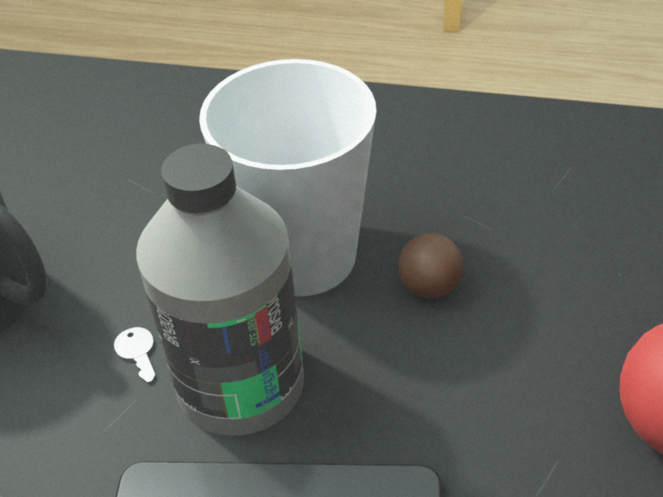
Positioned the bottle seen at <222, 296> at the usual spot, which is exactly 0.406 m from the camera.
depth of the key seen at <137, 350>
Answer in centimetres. 52.1 cm
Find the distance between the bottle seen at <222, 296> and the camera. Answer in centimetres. 40.6 cm
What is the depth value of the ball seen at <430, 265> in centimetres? 51.4 cm
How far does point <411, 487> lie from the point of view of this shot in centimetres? 44.8 cm
